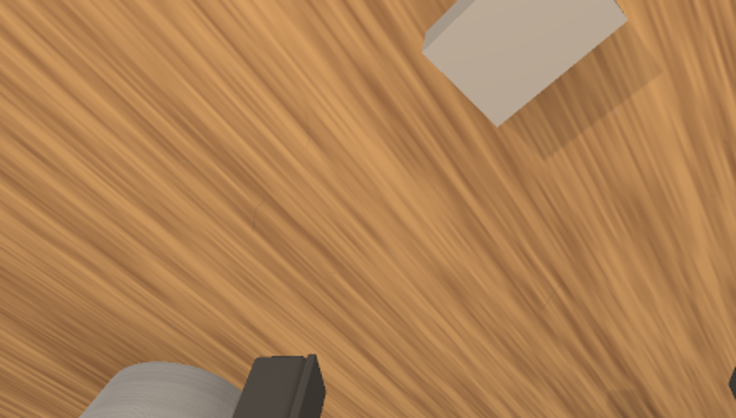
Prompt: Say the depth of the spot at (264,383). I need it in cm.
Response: 9.4 cm

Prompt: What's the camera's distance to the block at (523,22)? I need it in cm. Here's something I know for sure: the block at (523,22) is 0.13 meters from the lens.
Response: 13 cm

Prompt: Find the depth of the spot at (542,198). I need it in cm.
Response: 17.6 cm

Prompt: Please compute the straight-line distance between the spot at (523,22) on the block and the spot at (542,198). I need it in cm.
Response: 6.6 cm

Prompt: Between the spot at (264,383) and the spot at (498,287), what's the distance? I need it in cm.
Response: 12.8 cm

